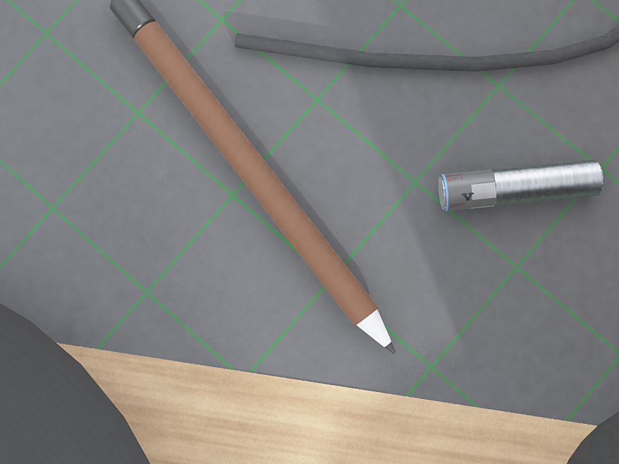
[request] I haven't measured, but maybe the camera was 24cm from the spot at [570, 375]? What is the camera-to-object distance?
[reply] In camera coordinates, the spot at [570, 375] has a depth of 24.8cm.
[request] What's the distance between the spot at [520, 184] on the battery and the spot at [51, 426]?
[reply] A string stretched from the spot at [520, 184] on the battery to the spot at [51, 426] would measure 14.5cm.
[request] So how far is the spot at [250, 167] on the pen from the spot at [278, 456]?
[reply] Straight-line distance, the spot at [250, 167] on the pen to the spot at [278, 456]: 8.2cm.
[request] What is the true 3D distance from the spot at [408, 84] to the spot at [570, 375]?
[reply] The direct distance between the spot at [408, 84] and the spot at [570, 375] works out to 9.5cm.
